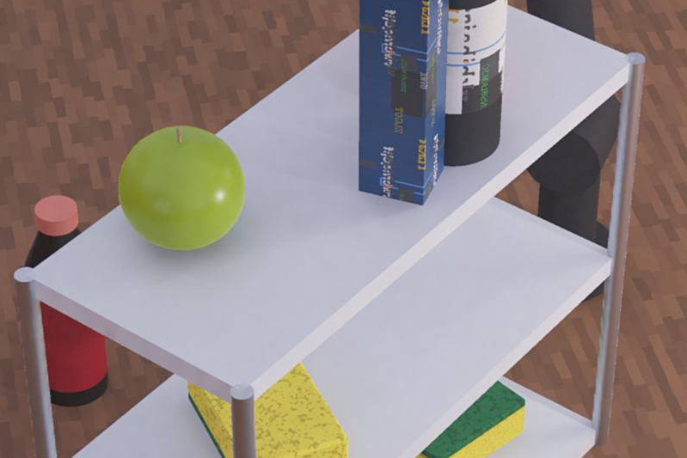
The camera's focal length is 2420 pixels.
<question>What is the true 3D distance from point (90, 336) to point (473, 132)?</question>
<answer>Around 0.43 metres.</answer>
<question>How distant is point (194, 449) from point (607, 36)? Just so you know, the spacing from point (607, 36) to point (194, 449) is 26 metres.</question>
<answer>Roughly 0.81 metres. The 26 metres figure must have the wrong number or unit.</answer>
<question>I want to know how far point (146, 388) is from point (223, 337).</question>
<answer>They're about 0.48 metres apart.</answer>
